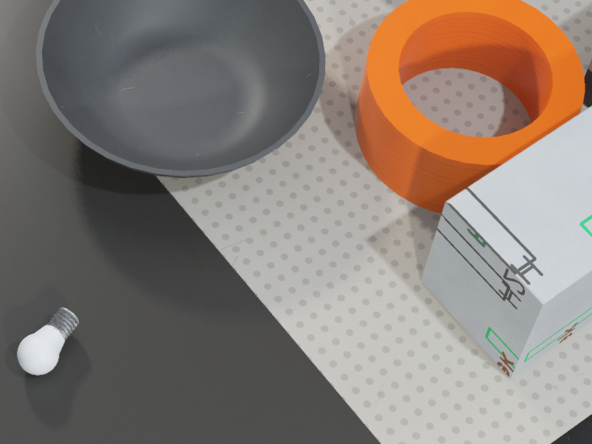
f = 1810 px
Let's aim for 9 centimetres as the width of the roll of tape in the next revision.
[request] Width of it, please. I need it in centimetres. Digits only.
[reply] 11.5
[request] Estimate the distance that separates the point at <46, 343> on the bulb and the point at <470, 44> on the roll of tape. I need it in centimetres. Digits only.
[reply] 27.4
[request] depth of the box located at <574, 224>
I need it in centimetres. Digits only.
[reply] 81
